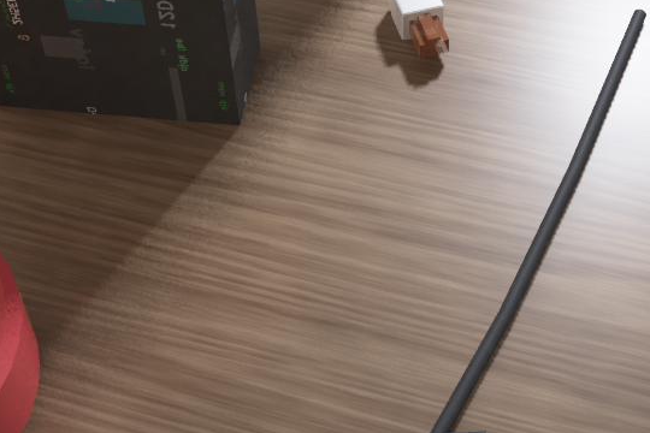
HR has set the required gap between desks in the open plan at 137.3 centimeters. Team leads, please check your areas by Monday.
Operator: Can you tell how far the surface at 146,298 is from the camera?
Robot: 46.5 centimeters
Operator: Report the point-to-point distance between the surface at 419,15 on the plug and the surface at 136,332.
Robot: 17 centimeters
